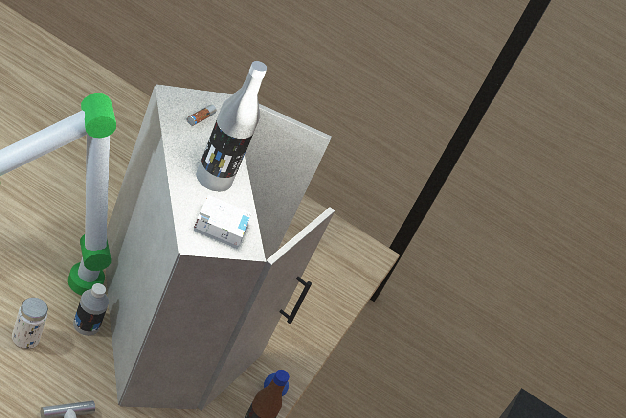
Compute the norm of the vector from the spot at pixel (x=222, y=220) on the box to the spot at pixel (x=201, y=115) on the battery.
About 0.3 meters.
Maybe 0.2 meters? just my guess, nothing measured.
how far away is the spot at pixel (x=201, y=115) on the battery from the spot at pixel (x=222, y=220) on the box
About 0.3 meters.
